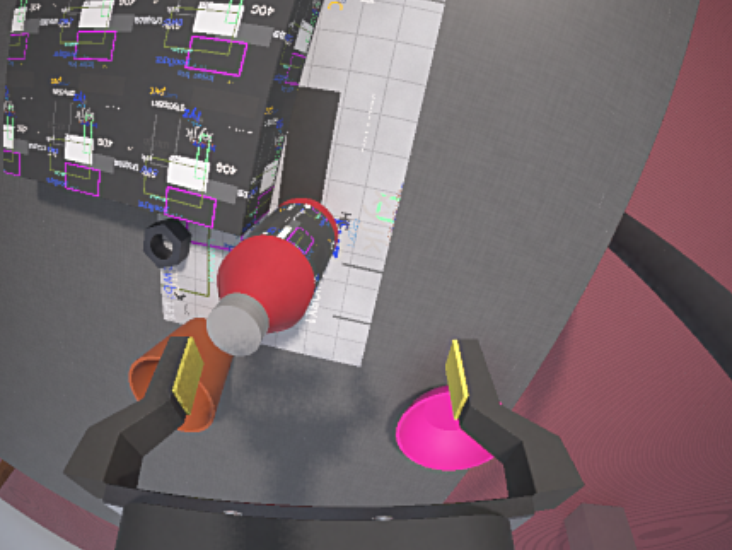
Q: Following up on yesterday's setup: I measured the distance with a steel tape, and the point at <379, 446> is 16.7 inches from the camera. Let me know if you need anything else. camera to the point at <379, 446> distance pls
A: 16.7 inches.
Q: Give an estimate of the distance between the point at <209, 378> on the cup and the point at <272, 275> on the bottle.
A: 6 inches.
